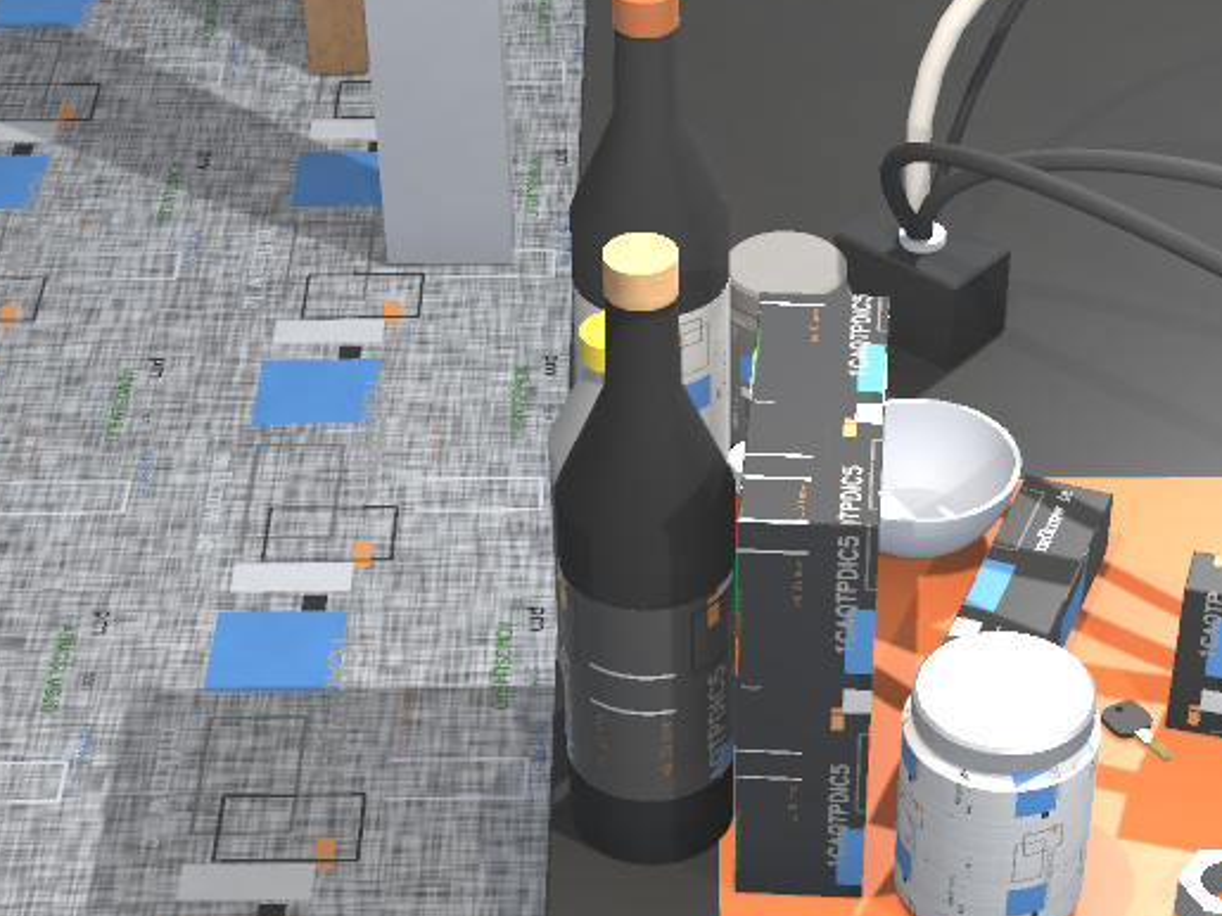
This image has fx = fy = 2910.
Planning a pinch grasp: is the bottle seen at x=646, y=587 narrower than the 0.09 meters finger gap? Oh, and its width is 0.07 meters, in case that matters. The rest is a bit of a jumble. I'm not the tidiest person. Yes
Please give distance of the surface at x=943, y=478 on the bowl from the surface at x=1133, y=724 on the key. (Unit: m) 0.19 meters
